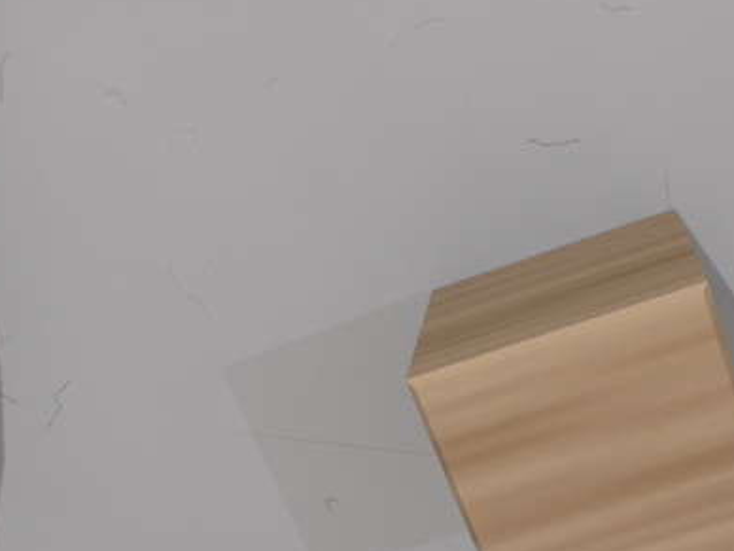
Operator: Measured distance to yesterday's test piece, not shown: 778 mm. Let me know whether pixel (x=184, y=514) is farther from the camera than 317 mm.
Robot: No.
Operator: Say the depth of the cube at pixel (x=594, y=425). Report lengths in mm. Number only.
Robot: 149
